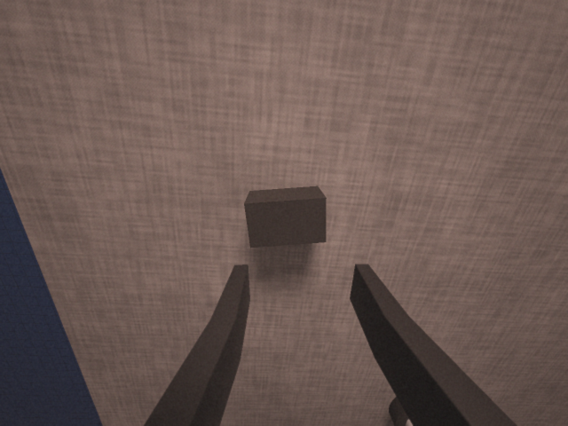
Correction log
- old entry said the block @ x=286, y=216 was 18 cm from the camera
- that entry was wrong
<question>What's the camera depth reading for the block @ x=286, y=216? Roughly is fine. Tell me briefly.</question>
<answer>Roughly 15 cm from the viewpoint.</answer>
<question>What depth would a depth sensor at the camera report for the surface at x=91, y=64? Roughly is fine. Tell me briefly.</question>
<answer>14 cm from the camera.</answer>
